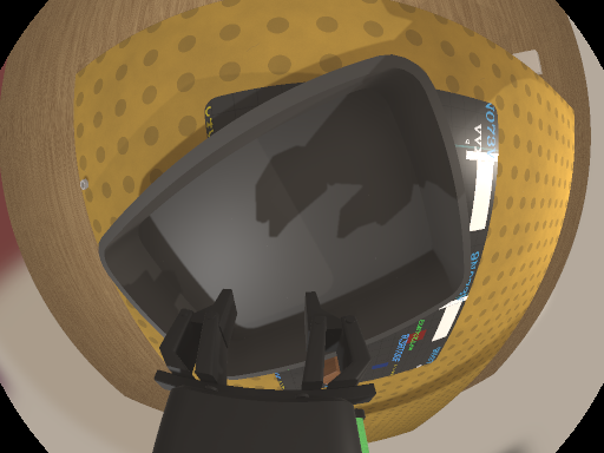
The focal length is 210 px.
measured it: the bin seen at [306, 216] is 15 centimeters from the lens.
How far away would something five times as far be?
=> 75 centimeters
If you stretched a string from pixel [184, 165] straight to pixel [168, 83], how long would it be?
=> 9.1 centimeters
